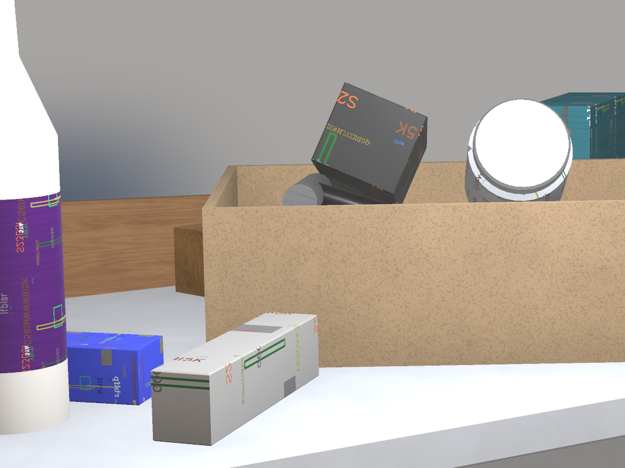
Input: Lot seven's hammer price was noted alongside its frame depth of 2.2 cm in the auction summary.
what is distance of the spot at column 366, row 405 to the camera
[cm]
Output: 104.3 cm
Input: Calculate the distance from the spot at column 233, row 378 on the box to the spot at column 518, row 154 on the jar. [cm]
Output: 36.8 cm
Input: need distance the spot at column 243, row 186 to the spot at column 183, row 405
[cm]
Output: 49.3 cm
